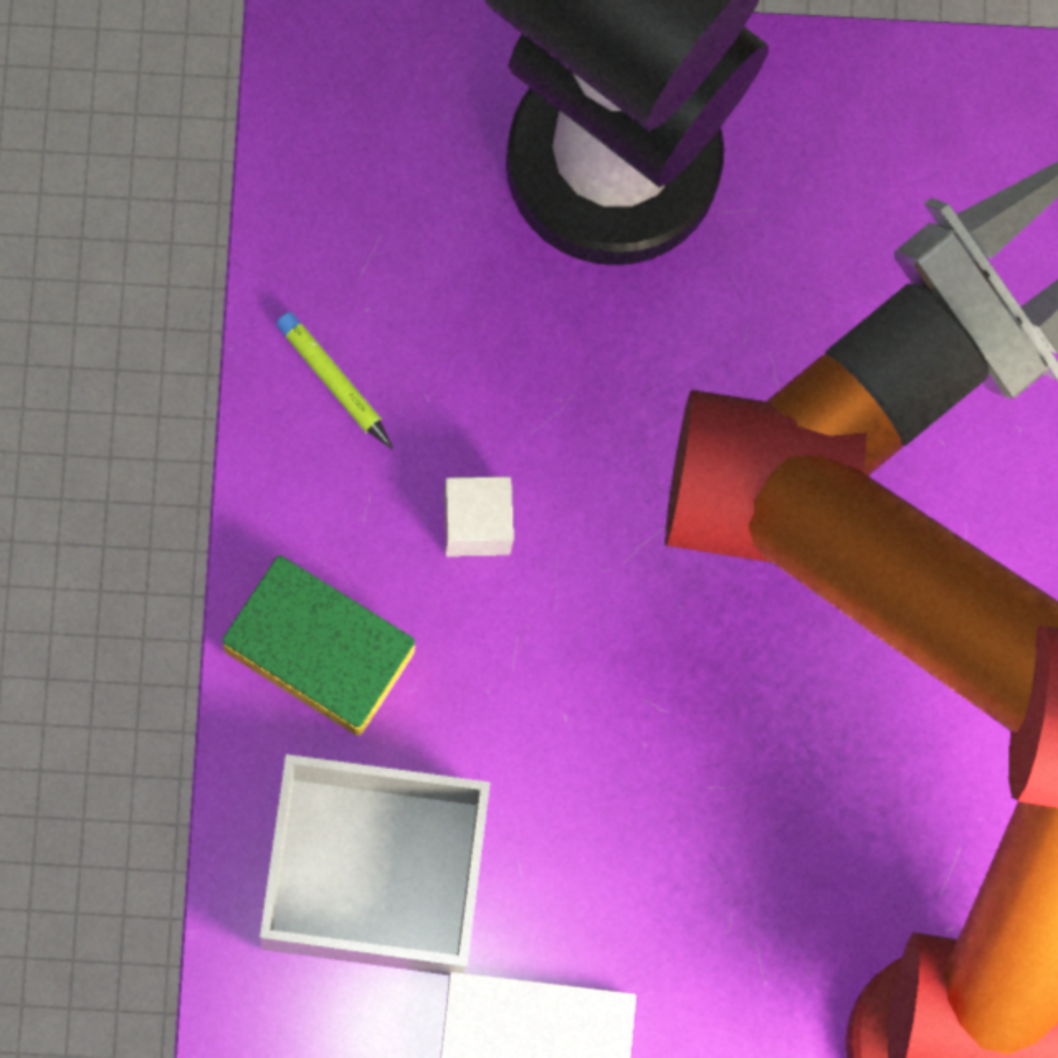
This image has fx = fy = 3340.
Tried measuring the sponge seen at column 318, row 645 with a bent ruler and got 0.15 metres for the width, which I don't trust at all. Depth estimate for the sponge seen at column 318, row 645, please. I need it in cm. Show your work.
True size ≈ 6.9 cm
Edges: (289, 691), (348, 598)
Apparent size = √((348 − 289)² + (691 − 598)²) = 110 px
Depth = focal length × true size / apparent size = 3340 × 6.9 / 110 = 209.5 cm
